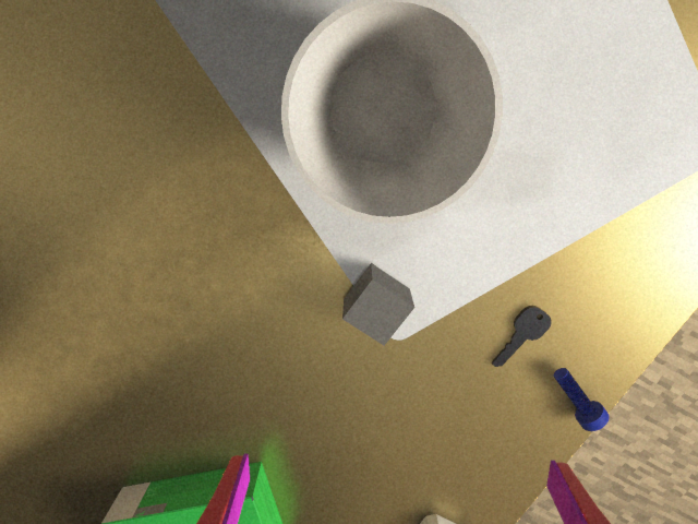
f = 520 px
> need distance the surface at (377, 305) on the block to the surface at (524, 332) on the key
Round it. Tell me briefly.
Approximately 10 centimeters.
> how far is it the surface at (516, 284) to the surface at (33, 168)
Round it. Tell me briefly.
I get 30 centimeters.
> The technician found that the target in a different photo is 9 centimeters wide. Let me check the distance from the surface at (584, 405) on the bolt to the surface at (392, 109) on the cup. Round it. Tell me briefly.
22 centimeters
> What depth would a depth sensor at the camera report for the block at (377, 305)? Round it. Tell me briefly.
Maybe 30 centimeters.
